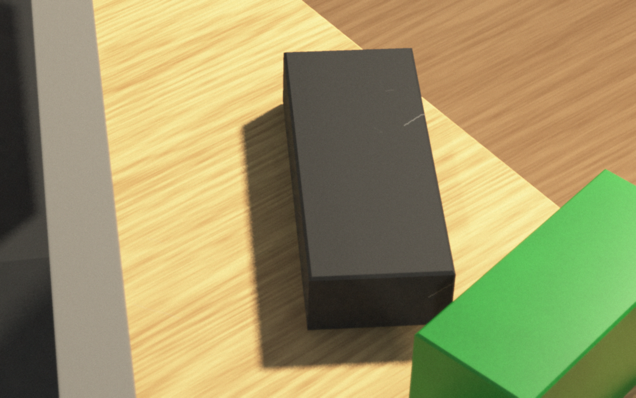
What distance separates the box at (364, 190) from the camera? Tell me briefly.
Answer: Approximately 50 cm.
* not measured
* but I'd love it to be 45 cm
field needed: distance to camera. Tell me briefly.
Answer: Maybe 50 cm.
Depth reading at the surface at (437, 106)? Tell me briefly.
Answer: Roughly 185 cm from the viewpoint.
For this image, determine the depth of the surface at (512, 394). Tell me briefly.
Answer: The depth is 42 cm.
